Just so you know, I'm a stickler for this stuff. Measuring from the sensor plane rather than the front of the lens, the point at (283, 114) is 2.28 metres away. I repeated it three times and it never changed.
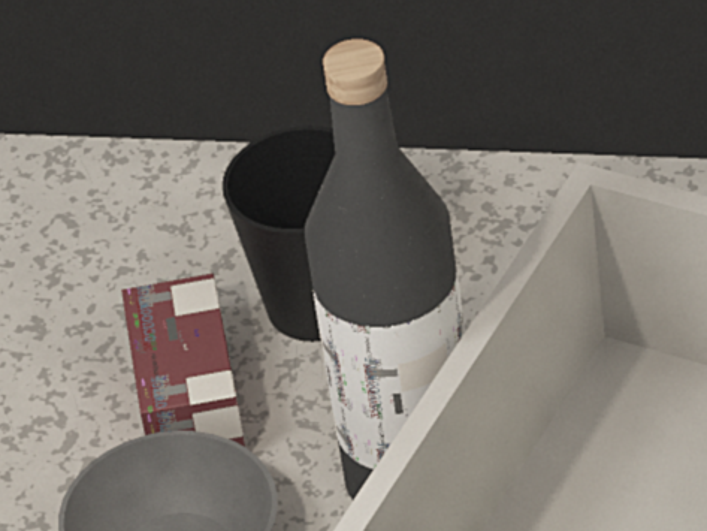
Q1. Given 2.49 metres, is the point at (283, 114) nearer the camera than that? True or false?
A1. True.

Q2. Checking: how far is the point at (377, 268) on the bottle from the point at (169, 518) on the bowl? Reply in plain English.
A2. Straight-line distance, the point at (377, 268) on the bottle to the point at (169, 518) on the bowl: 0.19 metres.

